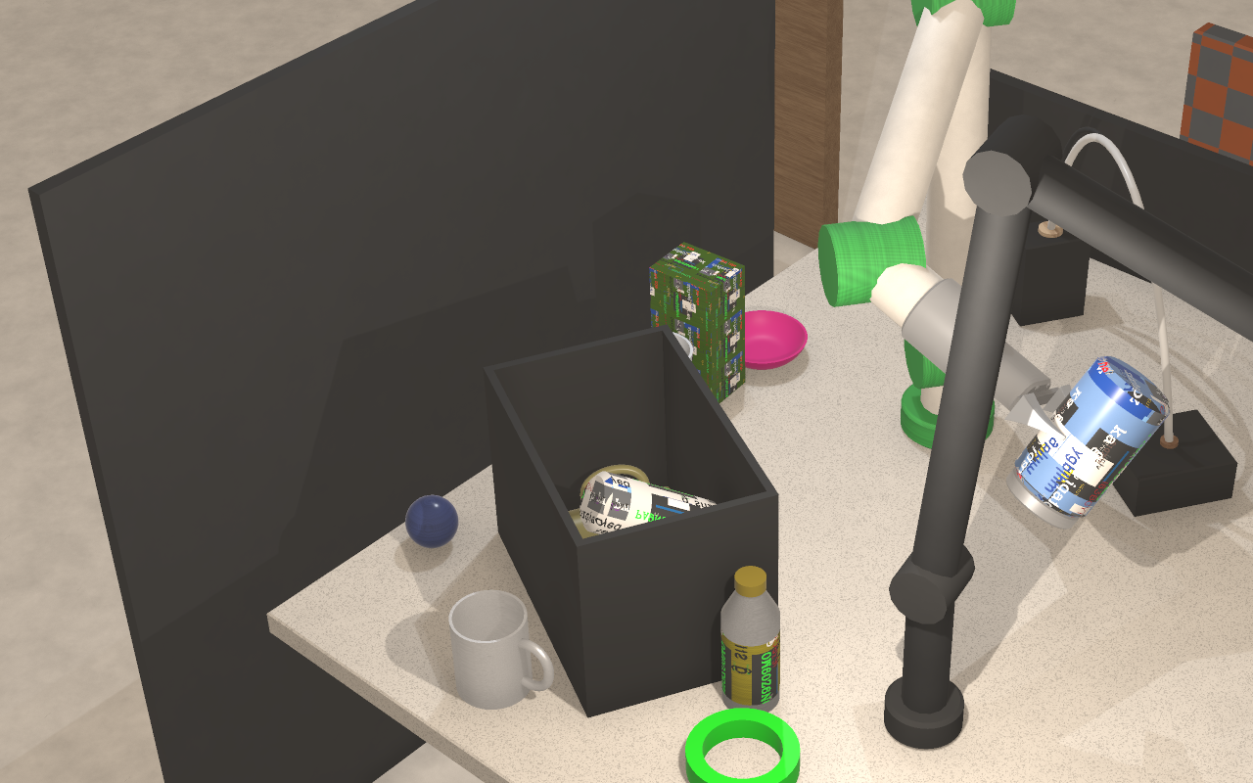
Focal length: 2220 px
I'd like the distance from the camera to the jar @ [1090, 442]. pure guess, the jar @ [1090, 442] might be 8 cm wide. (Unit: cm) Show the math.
True span ≈ 8.1 cm
Edge pixels: (1051, 415), (1122, 471)
Apparent span = √((1122 − 1051)² + (471 − 415)²) = 90 px
Distance from the camera = focal length × true span ÷ apparent span = 2220 × 8.1 ÷ 90 = 199.8 cm
